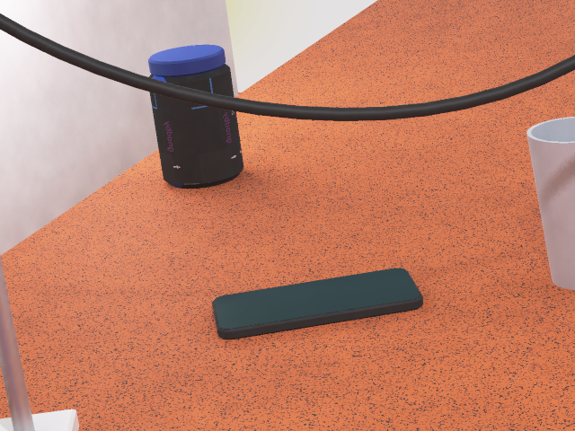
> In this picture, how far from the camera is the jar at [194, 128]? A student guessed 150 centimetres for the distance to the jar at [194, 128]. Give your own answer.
134.1 centimetres
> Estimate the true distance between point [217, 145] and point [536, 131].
41.6 centimetres
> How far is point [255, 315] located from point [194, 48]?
43.4 centimetres
